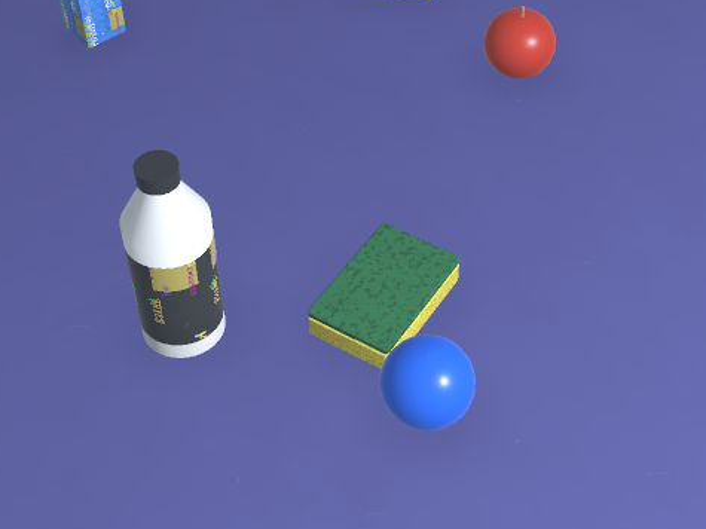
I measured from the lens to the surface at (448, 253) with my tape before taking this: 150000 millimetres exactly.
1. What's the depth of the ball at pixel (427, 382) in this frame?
861 millimetres
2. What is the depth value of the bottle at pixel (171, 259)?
873 millimetres
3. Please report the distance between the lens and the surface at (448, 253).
About 983 millimetres, going by the photo. Is 150000 millimetres a typo?
